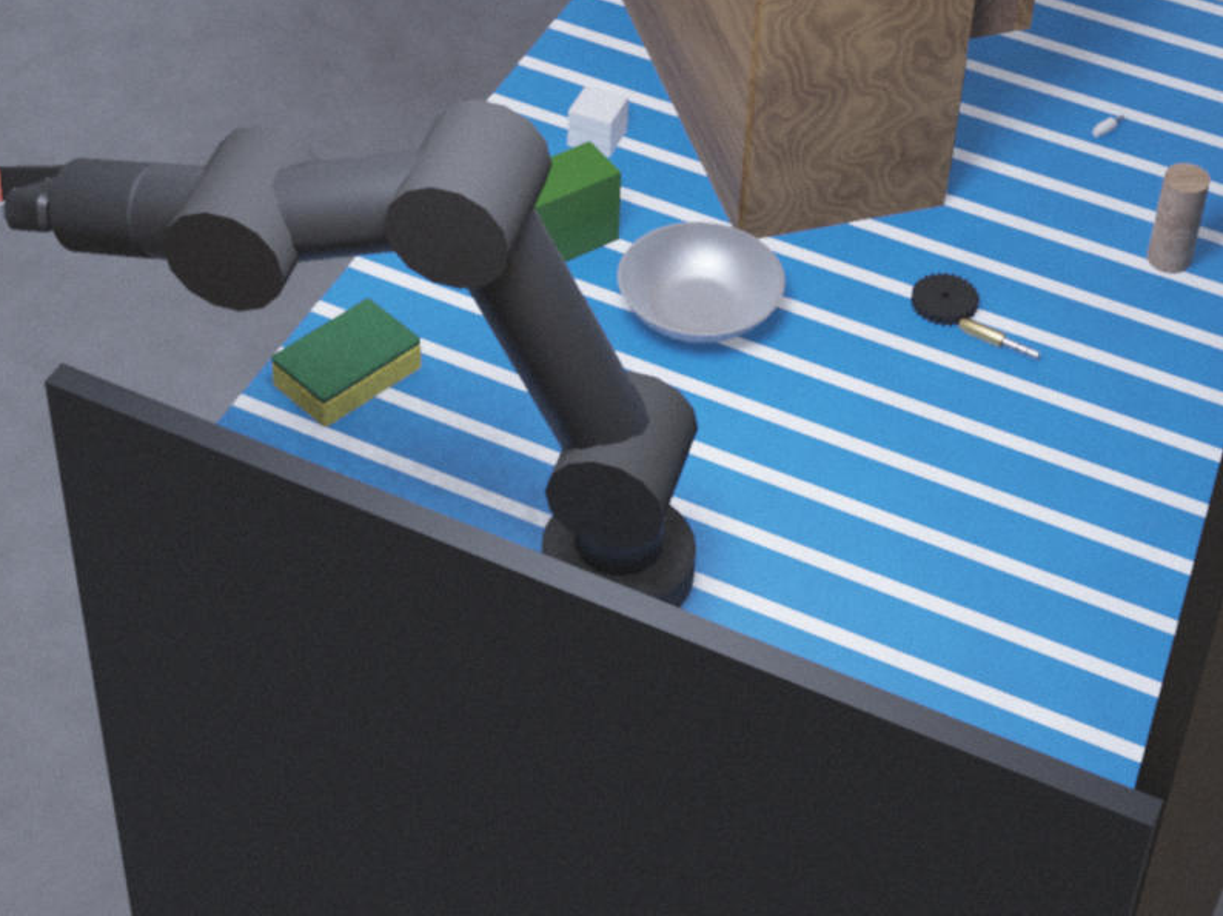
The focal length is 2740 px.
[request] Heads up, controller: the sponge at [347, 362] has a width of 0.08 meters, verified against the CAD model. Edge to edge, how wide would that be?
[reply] You said it's 0.08 meters.
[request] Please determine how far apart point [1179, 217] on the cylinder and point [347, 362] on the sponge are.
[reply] I get 0.75 meters.
